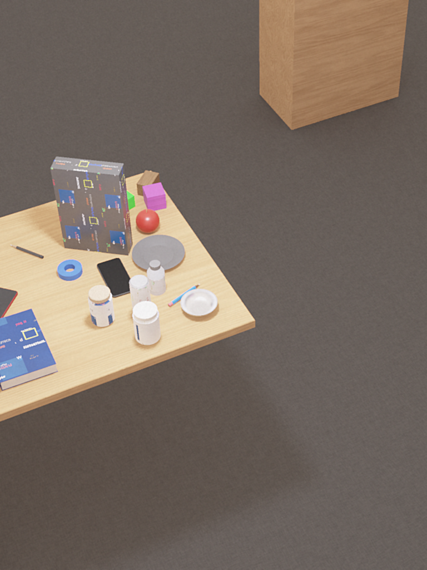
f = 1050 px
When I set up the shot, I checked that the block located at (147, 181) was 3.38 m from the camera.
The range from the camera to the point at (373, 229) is 4.38 m.
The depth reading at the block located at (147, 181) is 3.38 m.
